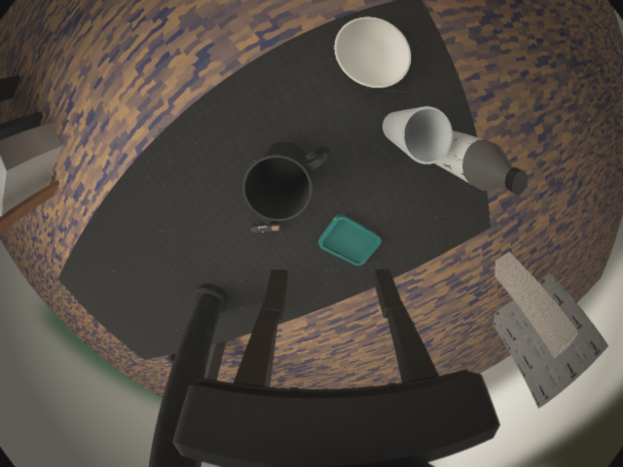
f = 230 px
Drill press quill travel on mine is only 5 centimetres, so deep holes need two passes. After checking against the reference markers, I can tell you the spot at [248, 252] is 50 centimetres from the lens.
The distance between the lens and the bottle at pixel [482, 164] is 24.5 centimetres.
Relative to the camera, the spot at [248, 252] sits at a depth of 50 centimetres.
